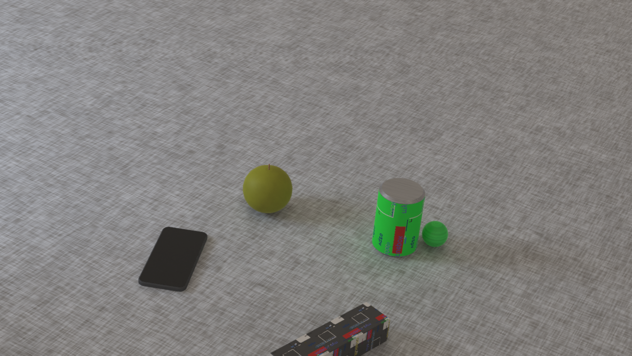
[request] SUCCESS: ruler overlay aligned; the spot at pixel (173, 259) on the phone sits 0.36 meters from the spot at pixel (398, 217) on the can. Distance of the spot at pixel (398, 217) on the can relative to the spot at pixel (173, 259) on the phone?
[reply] It comes to 0.36 meters.
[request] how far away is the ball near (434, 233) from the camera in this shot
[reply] Depth: 1.75 meters.
